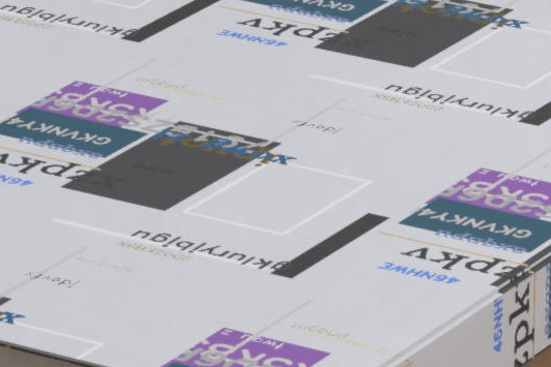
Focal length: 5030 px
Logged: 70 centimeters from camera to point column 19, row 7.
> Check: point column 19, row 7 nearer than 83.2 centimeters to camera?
yes
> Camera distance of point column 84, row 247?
61.6 centimeters
